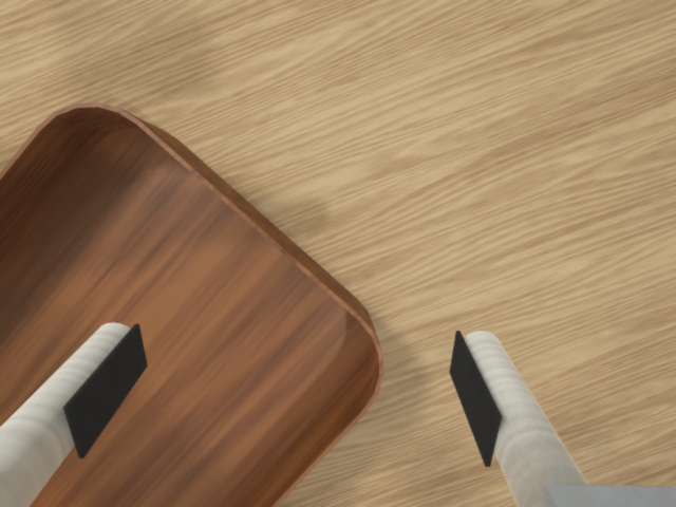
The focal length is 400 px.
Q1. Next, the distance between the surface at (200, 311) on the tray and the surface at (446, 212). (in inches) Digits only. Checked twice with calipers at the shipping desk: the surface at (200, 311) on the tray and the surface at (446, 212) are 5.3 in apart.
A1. 5.3

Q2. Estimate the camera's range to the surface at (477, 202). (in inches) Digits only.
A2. 7.8

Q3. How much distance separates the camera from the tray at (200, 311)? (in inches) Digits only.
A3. 8

